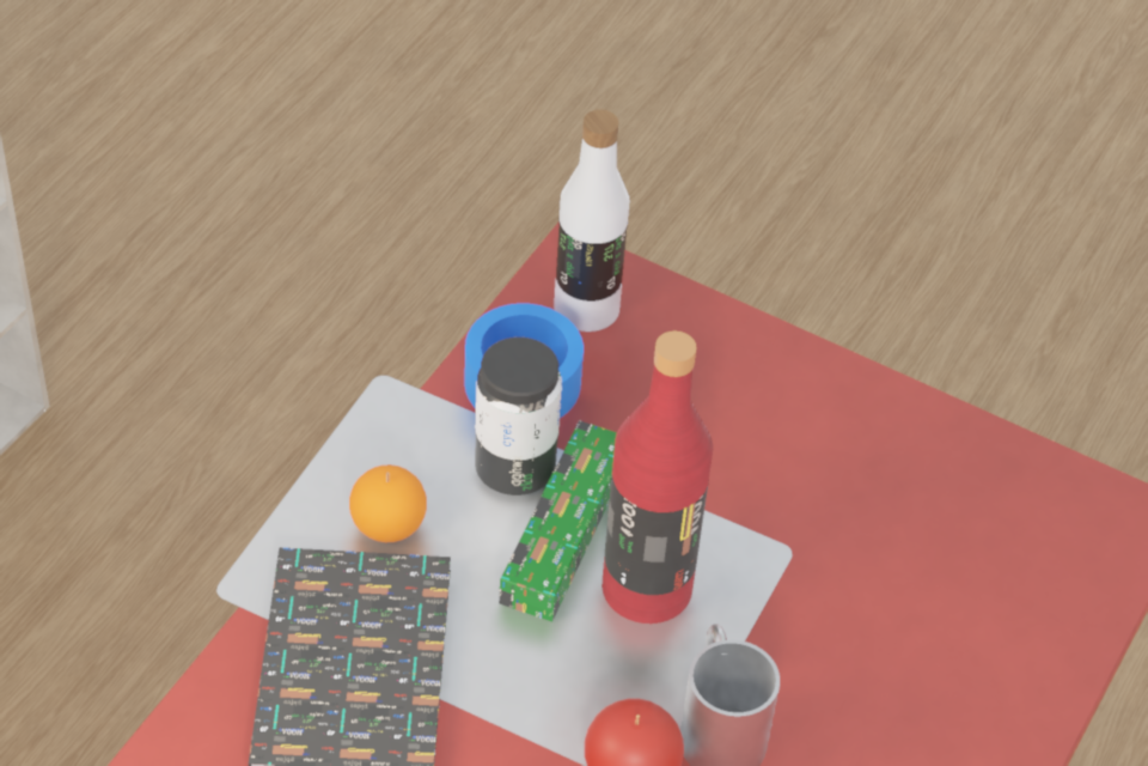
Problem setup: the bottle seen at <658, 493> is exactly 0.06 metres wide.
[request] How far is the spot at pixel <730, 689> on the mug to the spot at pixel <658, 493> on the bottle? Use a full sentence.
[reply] A straight line from the spot at pixel <730, 689> on the mug to the spot at pixel <658, 493> on the bottle would be 0.15 metres long.
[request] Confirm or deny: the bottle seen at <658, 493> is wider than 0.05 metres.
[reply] Yep
